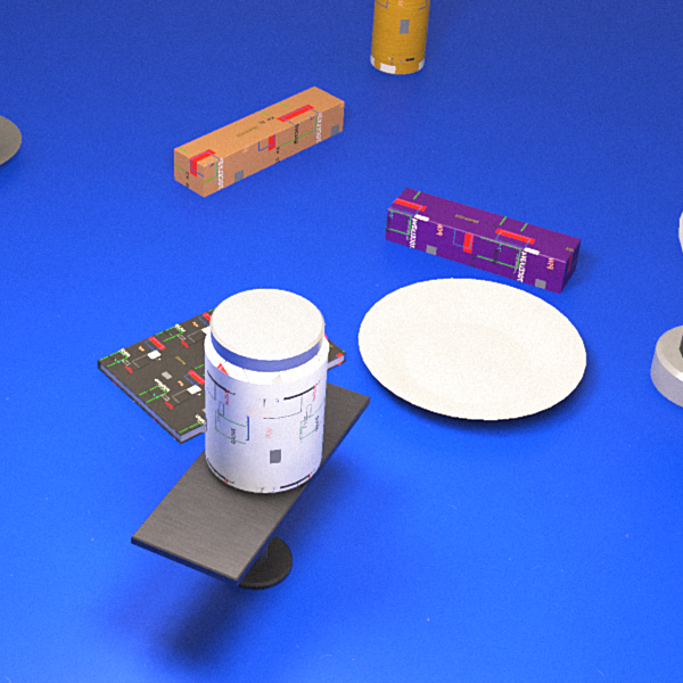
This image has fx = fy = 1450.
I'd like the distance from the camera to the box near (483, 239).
141.8 centimeters.
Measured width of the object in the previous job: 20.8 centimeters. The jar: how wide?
8.2 centimeters.
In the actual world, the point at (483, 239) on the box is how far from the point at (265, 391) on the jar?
51.8 centimeters.
